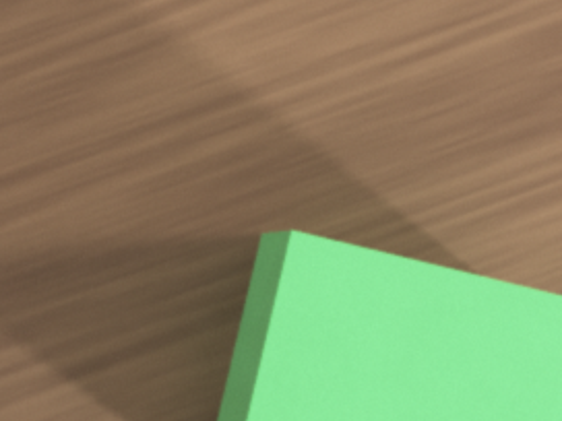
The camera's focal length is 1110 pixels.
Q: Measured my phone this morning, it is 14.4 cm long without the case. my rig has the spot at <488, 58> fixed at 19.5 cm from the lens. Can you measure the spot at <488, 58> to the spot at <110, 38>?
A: Around 6.6 cm.
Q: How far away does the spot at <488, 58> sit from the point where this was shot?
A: 19.5 cm.
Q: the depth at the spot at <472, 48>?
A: Around 19.5 cm.
